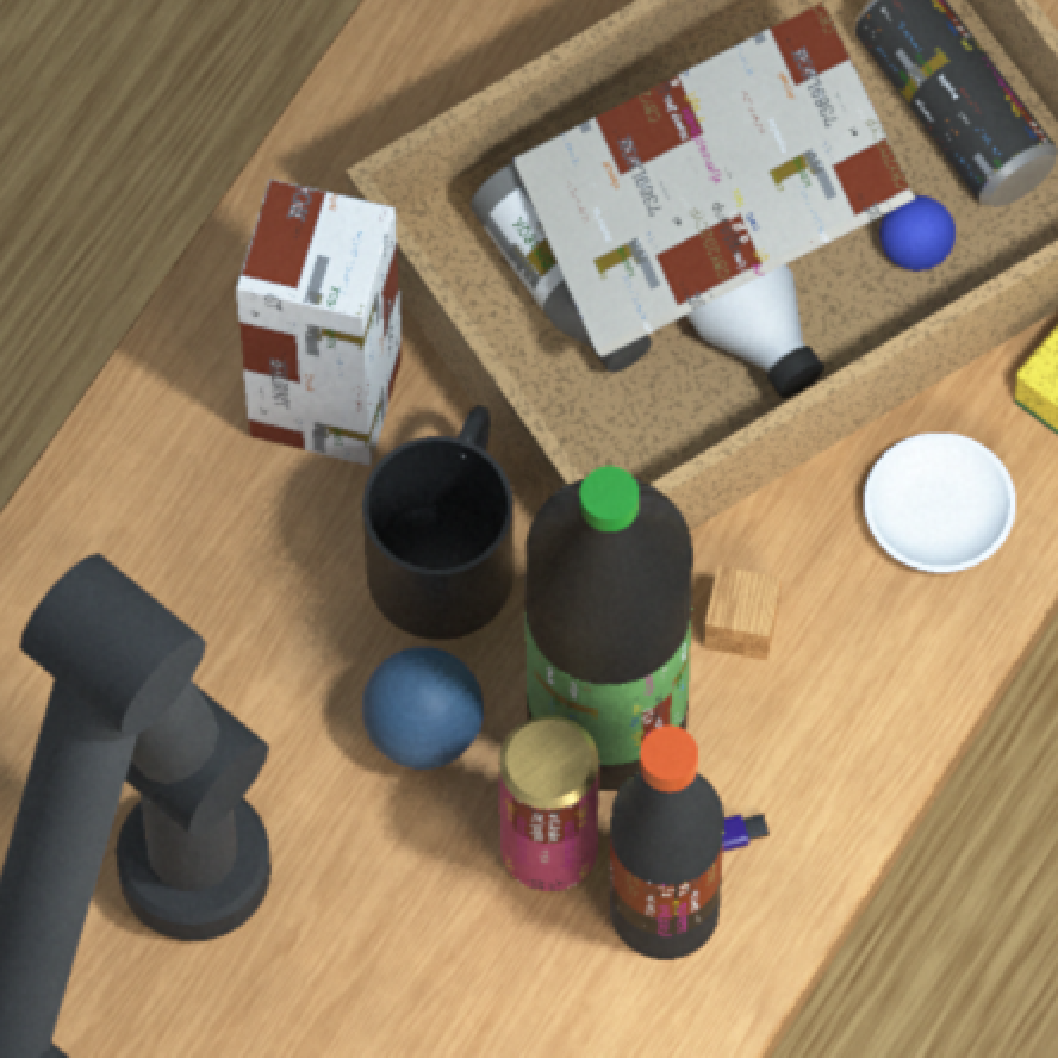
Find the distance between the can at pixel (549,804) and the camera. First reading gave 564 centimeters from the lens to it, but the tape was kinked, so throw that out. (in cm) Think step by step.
Physical size ≈ 5.1 cm
Endpoints: (501, 803), (596, 803)
Size in the image = 596 - 501 = 95 px
Focal length ≈ 8130 px
Distance = focal length * physical size / size in the image = 8130 * 5.1 / 95 = 436.5 cm
